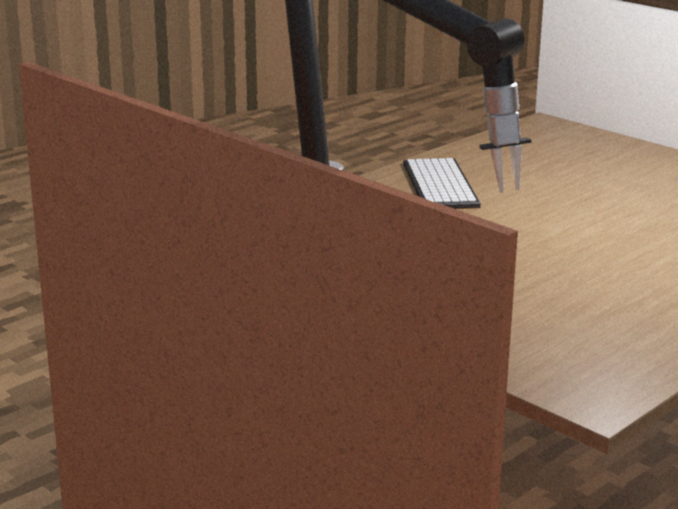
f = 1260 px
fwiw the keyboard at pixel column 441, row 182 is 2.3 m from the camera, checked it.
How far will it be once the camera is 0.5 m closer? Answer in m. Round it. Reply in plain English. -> That would be 1.8 m.
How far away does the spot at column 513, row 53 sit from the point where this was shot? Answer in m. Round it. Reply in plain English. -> The range from the camera to the spot at column 513, row 53 is 1.6 m.
